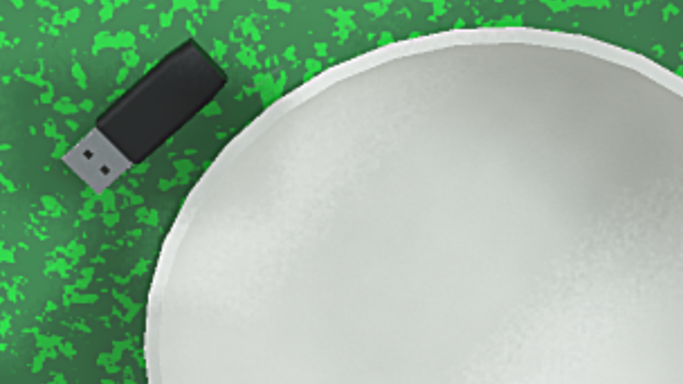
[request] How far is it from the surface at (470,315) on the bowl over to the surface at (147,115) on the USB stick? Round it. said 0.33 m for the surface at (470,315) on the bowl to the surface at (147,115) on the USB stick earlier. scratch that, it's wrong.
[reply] approximately 0.1 m
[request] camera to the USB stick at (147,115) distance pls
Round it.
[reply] approximately 0.22 m
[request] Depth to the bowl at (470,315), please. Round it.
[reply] approximately 0.24 m
